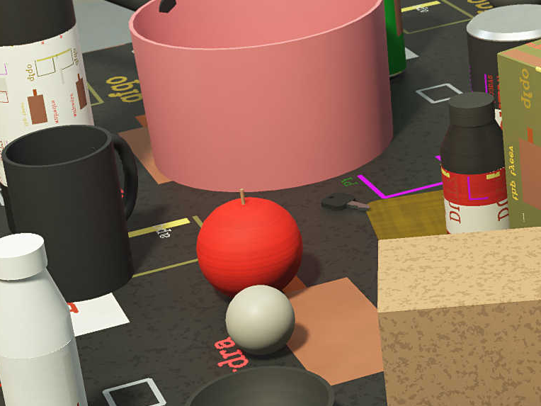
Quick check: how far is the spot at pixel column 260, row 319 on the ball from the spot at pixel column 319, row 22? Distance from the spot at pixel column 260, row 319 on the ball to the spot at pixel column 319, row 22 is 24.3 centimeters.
24.3 centimeters

